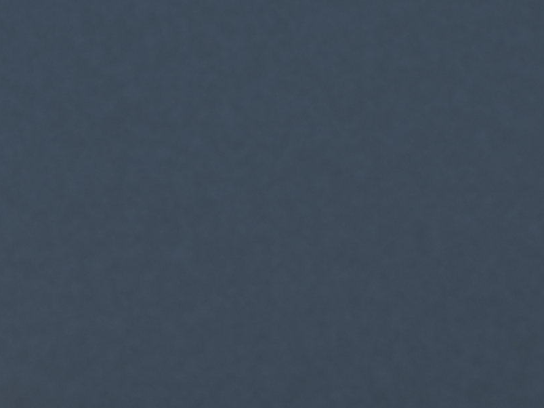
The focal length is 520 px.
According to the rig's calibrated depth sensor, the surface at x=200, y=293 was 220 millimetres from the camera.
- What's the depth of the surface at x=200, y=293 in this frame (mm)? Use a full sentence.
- The depth of the surface at x=200, y=293 is 220 millimetres.
